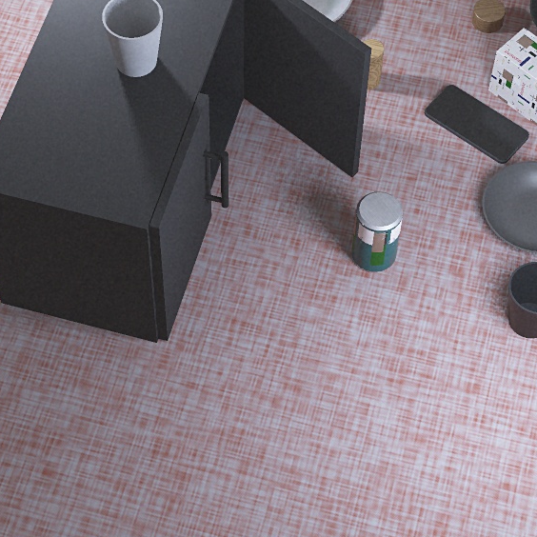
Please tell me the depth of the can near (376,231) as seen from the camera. 2.34 m
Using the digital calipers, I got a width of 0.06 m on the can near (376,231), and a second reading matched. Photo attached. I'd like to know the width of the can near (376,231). 0.06 m
